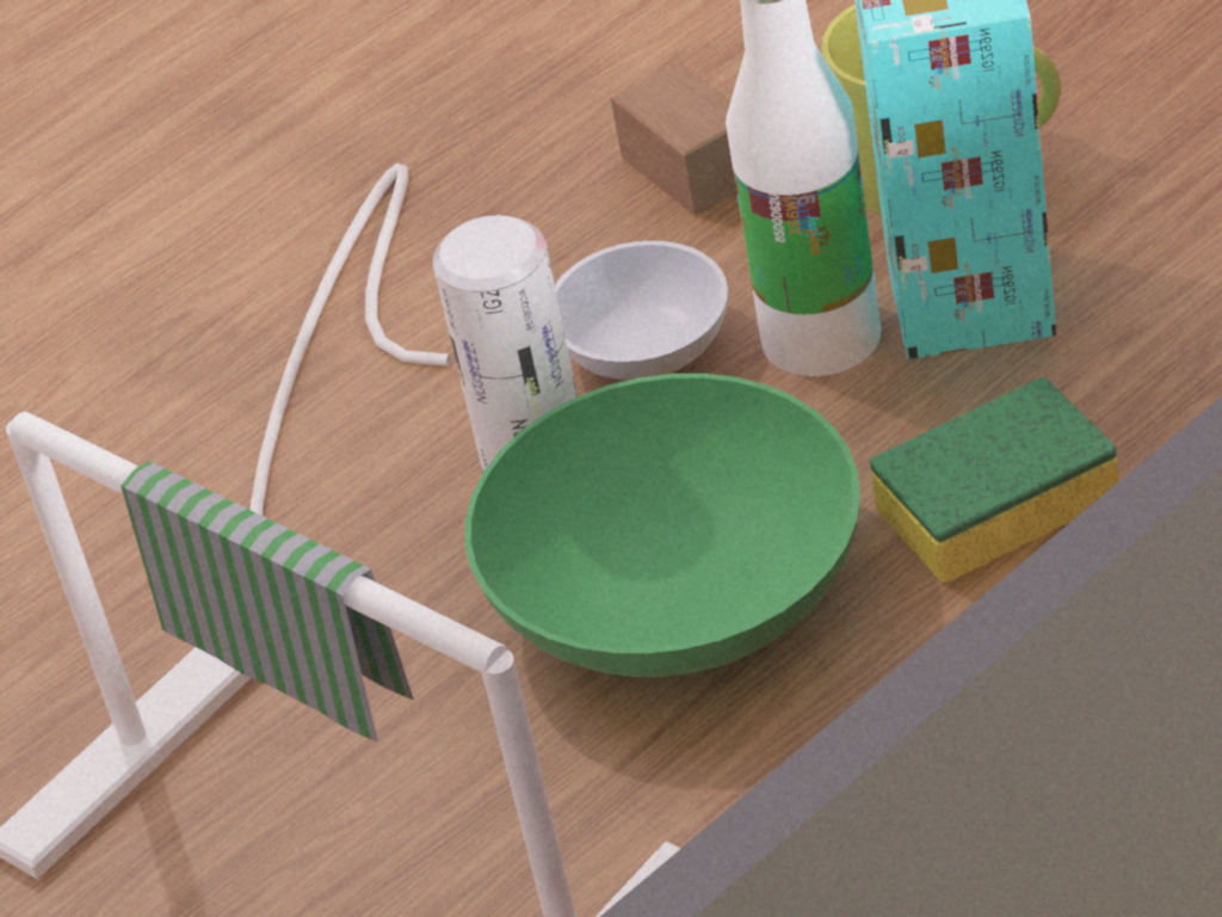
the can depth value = 160 centimetres
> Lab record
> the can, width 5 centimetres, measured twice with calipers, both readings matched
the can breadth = 5 centimetres
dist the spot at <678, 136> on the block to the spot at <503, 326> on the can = 22 centimetres
